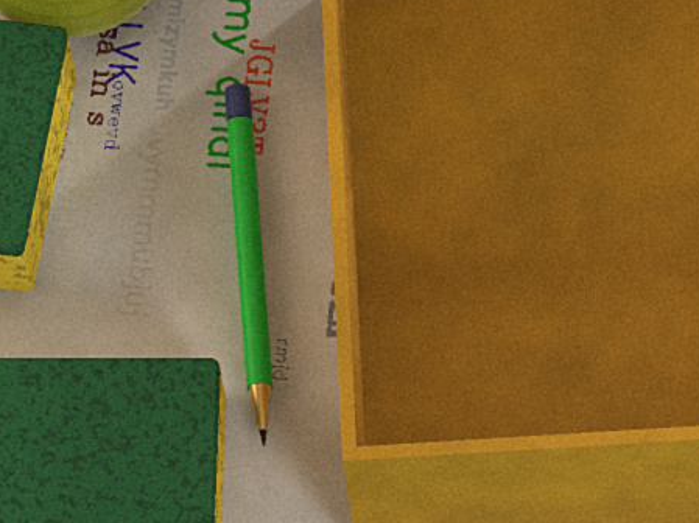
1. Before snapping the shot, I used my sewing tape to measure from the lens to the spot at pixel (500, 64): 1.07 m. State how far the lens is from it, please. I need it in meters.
1.07 m
